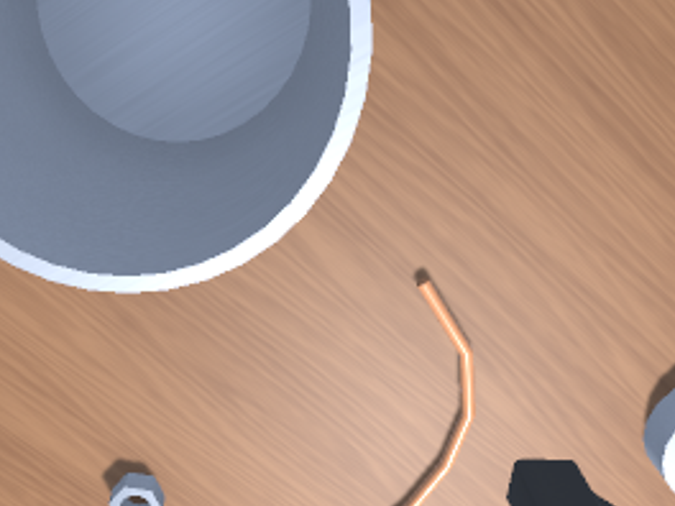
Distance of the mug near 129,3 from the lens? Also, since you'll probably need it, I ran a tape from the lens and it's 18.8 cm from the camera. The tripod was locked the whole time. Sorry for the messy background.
18.8 cm.
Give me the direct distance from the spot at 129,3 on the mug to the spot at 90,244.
Approximately 8.3 cm.
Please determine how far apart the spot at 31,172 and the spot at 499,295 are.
Approximately 13.5 cm.
